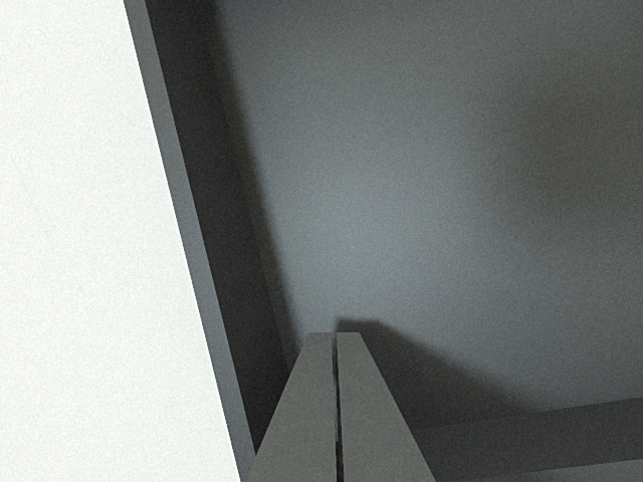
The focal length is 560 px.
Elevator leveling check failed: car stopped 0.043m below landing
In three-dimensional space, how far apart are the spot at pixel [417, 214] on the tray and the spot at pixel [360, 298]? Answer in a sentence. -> Measured in 3D, the distance from the spot at pixel [417, 214] on the tray to the spot at pixel [360, 298] is 0.022m.
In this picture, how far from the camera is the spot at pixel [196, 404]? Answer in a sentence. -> Relative to the camera, the spot at pixel [196, 404] sits at a depth of 0.138m.
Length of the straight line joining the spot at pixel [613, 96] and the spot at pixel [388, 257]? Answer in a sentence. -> The 3D distance between the spot at pixel [613, 96] and the spot at pixel [388, 257] comes to 0.053m.
